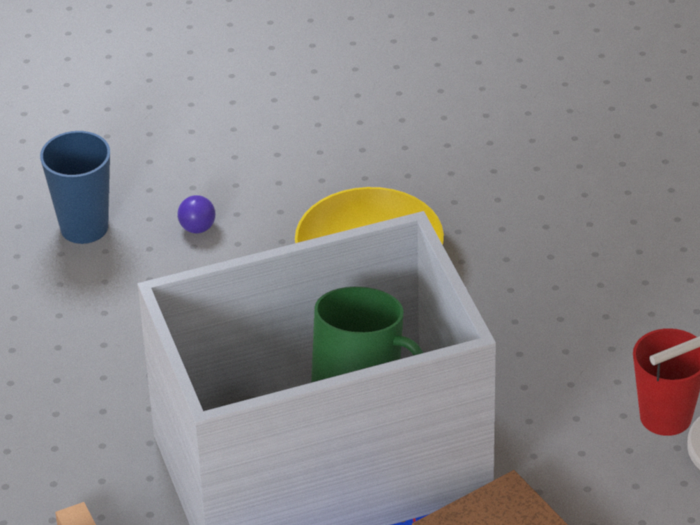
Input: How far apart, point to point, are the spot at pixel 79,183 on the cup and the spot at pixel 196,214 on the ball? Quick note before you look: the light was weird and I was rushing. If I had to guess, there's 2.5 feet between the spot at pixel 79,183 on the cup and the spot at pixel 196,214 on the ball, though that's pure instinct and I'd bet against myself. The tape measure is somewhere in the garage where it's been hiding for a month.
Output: roughly 0.5 feet
